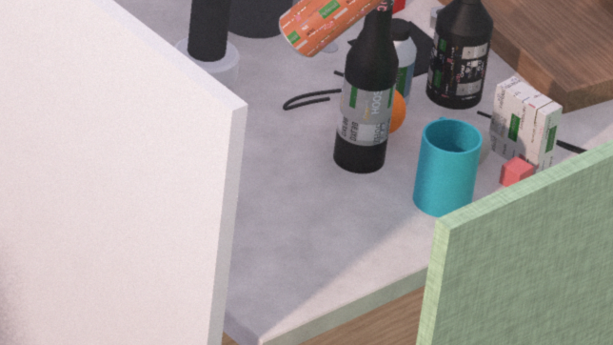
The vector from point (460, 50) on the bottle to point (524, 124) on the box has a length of 0.13 m.
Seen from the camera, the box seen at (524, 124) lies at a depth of 3.47 m.
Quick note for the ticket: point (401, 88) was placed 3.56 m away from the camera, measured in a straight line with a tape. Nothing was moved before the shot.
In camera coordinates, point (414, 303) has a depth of 4.43 m.
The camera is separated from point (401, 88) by 3.56 m.
